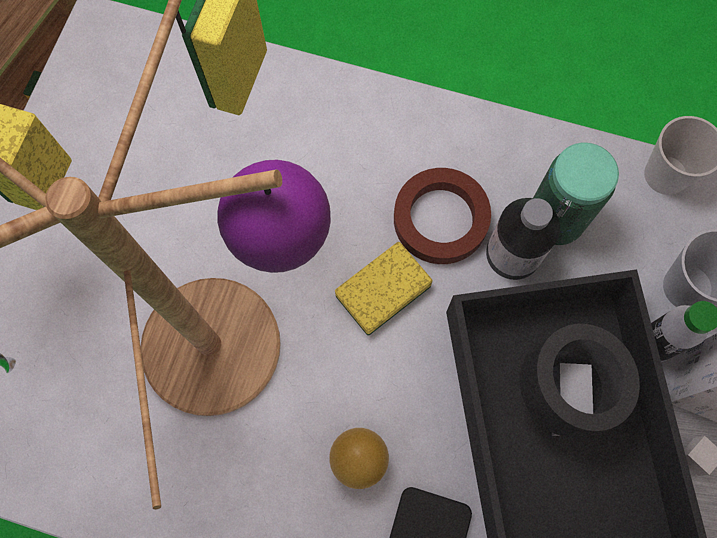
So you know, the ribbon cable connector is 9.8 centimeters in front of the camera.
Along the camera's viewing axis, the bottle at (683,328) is 76.8 centimeters out.
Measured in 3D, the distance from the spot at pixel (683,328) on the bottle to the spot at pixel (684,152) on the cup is 26.4 centimeters.
